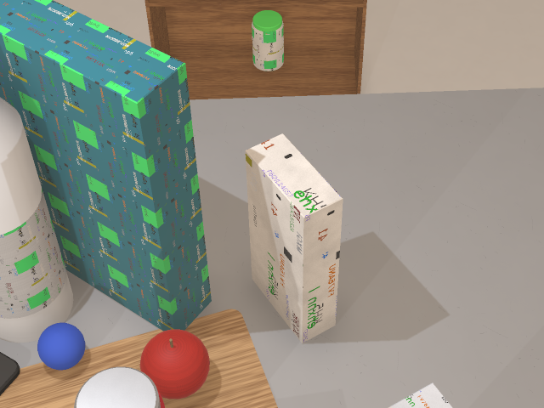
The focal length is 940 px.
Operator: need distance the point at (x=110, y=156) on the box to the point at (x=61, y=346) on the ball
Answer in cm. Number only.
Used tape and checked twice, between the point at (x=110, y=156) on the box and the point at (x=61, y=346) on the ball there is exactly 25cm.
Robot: 25
